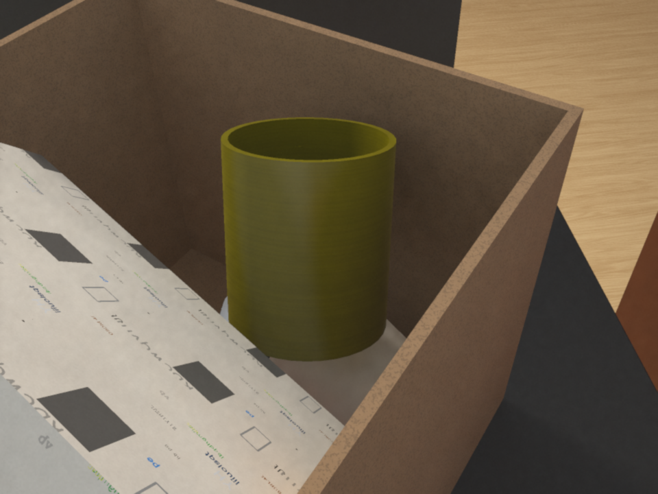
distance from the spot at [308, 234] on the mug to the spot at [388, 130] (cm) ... 9.4
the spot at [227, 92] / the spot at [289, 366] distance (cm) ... 16.2
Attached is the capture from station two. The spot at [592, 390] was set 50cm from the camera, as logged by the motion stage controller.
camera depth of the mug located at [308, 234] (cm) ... 32.5
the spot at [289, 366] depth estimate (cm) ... 40.9
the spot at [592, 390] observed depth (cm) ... 50
